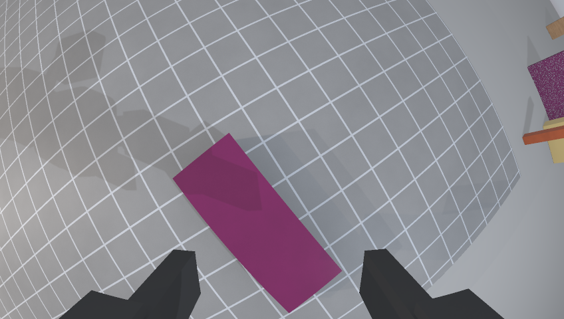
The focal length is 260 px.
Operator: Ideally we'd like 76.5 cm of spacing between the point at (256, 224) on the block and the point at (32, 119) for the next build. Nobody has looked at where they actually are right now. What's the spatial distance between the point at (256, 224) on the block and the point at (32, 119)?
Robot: approx. 27.6 cm
